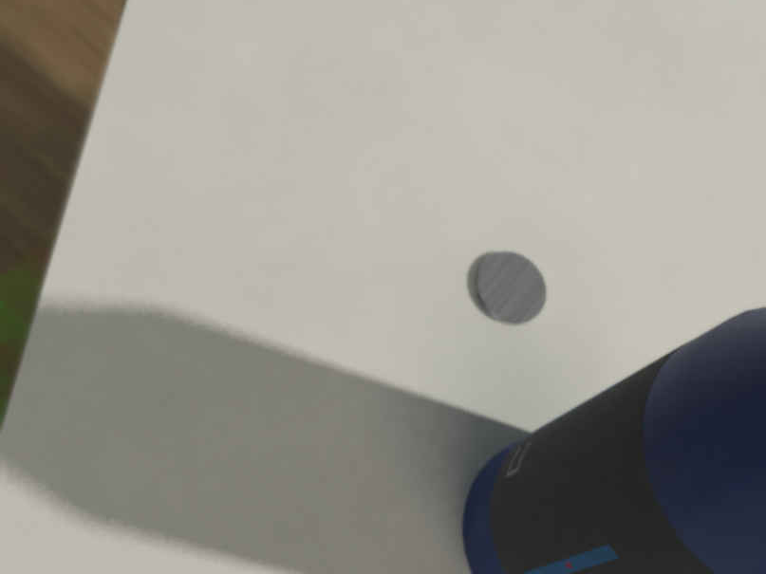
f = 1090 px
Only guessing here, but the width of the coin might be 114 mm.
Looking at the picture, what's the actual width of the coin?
about 18 mm
